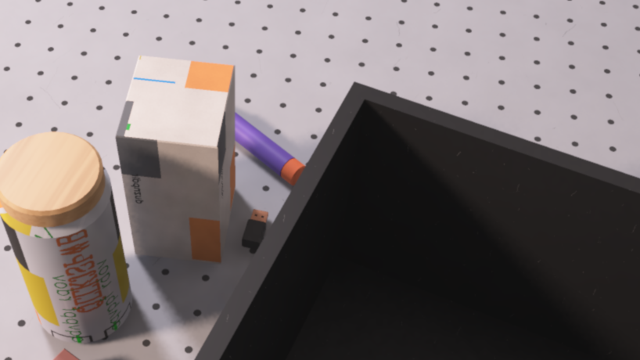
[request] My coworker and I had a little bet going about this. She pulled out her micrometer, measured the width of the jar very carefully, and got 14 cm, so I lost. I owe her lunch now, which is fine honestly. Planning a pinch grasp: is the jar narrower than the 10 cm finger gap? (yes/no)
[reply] No.
